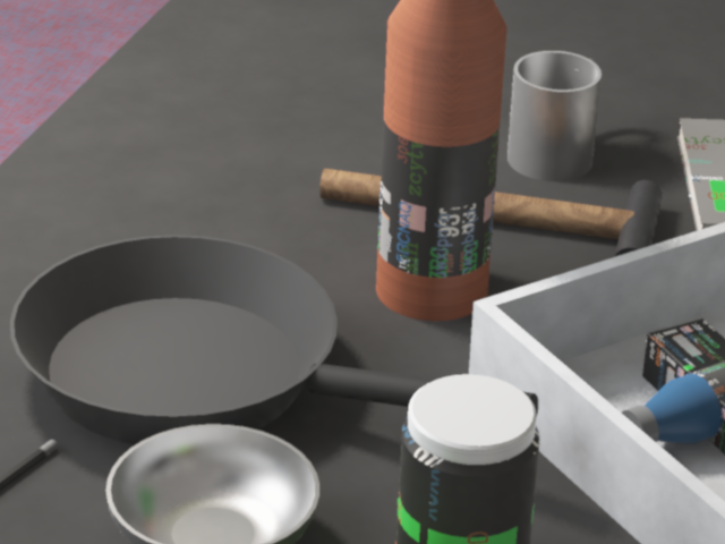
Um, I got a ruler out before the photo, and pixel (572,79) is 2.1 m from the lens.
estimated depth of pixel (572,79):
2.1 m.
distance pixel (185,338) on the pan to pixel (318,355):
0.12 m.
